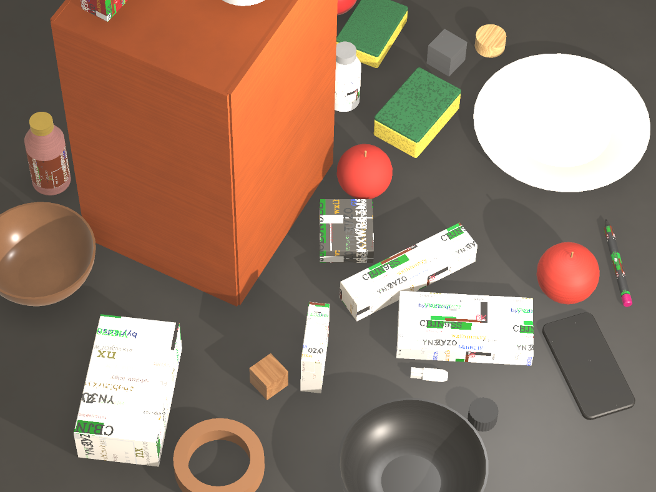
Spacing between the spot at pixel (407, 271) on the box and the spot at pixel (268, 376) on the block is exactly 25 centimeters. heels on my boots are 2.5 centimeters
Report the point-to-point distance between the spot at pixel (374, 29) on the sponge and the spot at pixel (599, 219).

It comes to 46 centimeters.

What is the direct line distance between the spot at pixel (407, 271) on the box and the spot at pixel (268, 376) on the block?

Based on your figure, 25 centimeters.

